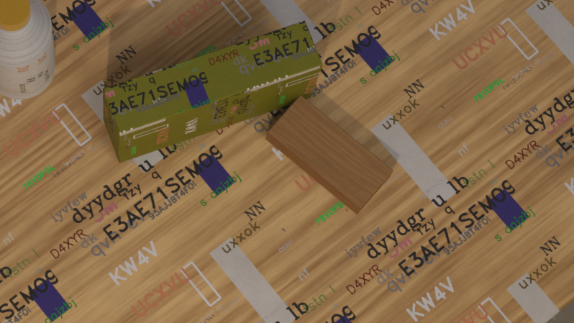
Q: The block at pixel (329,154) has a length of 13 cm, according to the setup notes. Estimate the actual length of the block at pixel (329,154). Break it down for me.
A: Actual size = 13.0 cm, as given
No estimate is needed, so the answer is 13.0 cm.
